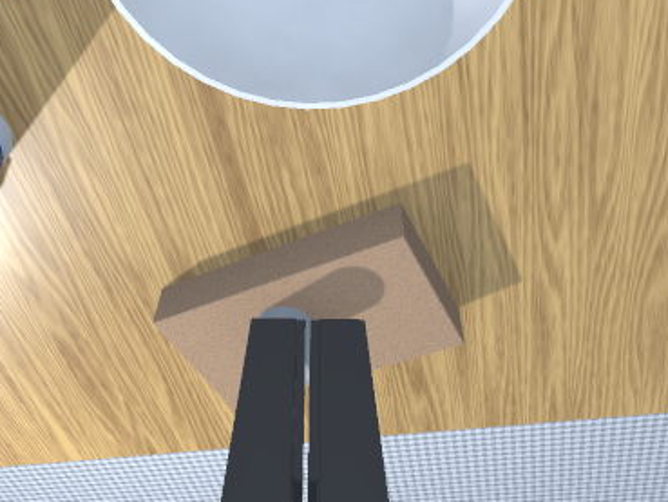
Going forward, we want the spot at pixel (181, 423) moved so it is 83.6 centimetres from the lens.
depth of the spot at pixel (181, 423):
58.2 centimetres
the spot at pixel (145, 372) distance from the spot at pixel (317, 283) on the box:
18.7 centimetres
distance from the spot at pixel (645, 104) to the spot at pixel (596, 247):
10.3 centimetres
